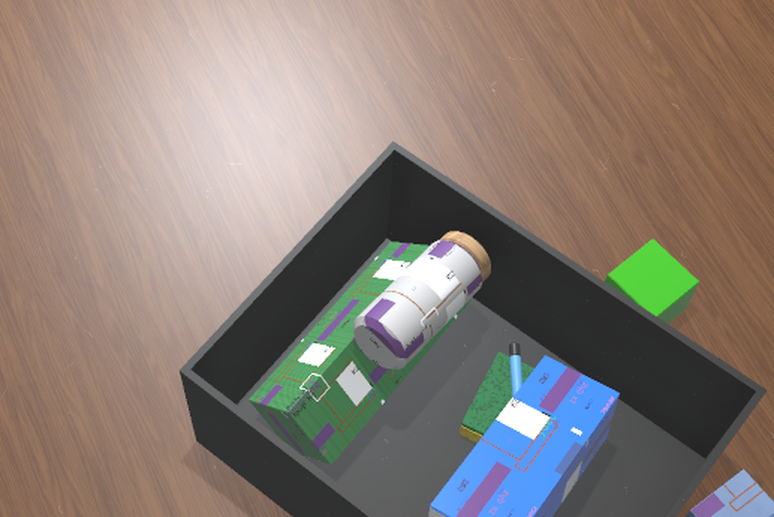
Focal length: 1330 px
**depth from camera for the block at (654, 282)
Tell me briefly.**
Depth: 129.4 centimeters.

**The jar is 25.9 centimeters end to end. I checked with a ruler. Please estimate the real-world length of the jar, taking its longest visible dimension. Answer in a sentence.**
It's 25.9 centimeters.

